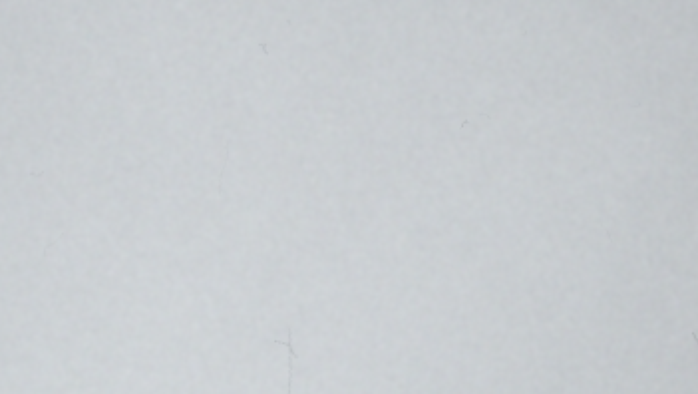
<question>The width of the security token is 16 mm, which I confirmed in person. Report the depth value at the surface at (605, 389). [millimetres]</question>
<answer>254 mm</answer>
